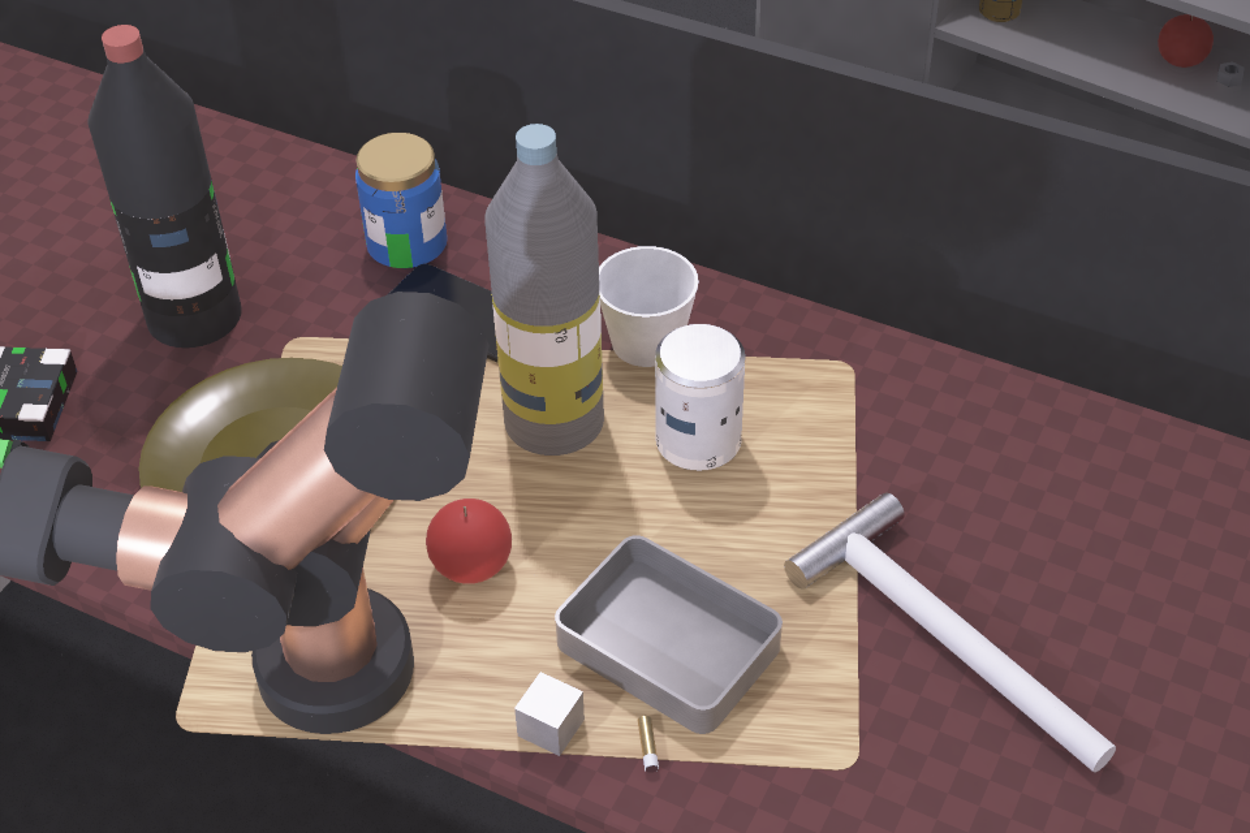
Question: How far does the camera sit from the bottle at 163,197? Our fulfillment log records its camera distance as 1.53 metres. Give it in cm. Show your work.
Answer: Distance ≈ 153.0 cm (as stated)
So the depth is 153.0 cm.
